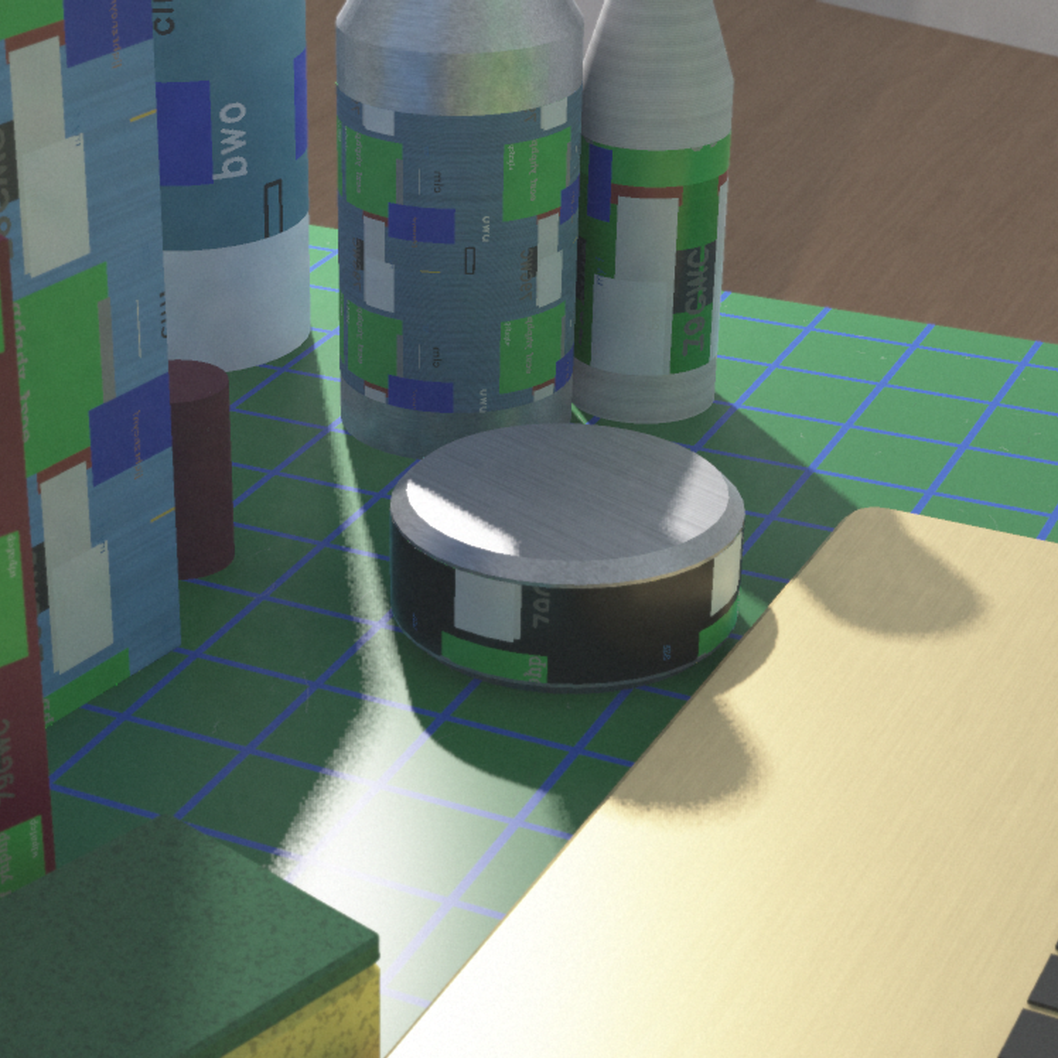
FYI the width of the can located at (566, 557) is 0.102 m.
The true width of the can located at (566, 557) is 0.102 m.
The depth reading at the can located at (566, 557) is 0.711 m.
